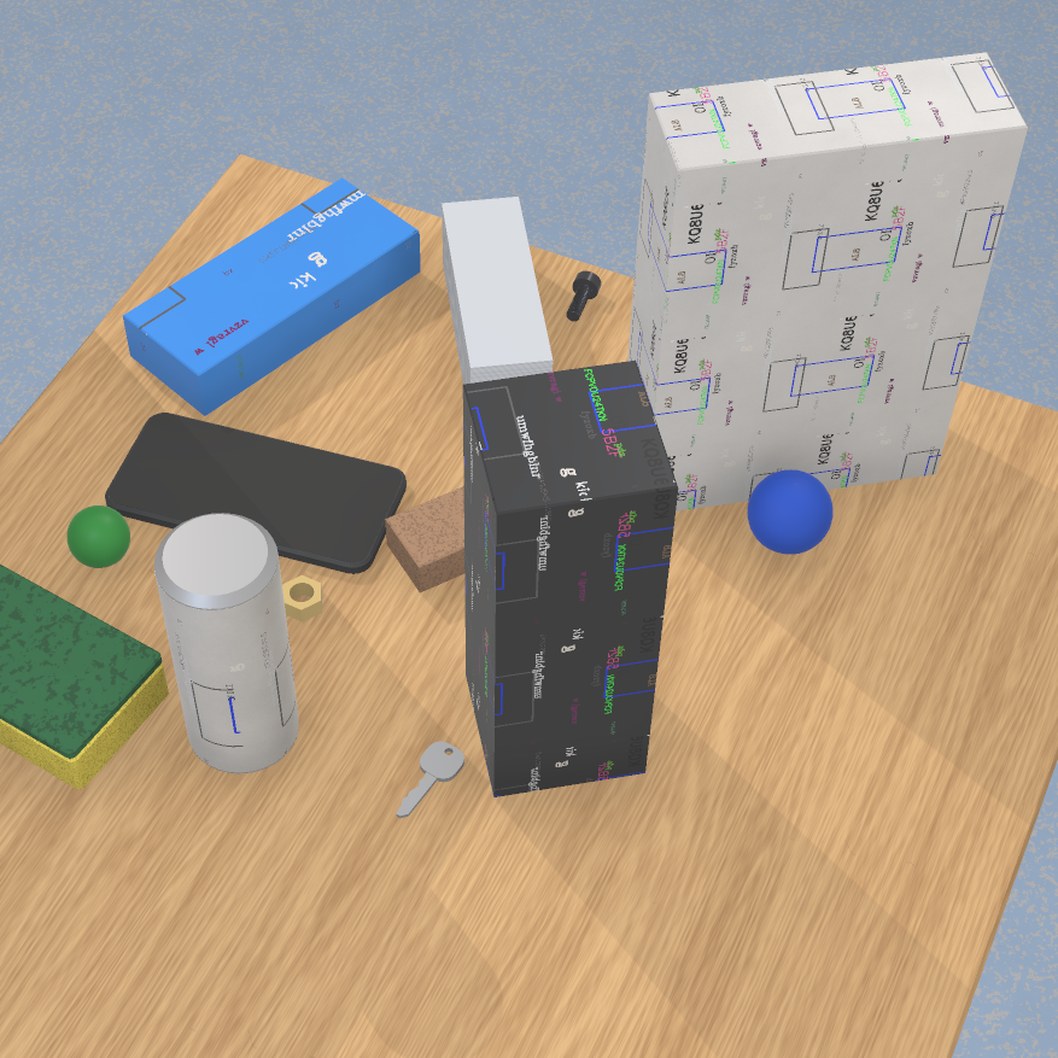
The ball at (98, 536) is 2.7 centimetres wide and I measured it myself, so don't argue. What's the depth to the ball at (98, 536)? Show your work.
Real size = 2.7 cm, as given
Edges: (66, 536), (129, 536)
Size in the image = 129 - 66 = 63 px
Focal length ≈ 2030 px
Distance from the camera = focal length * real size / size in the image = 2030 * 2.7 / 63 = 87.0 cm
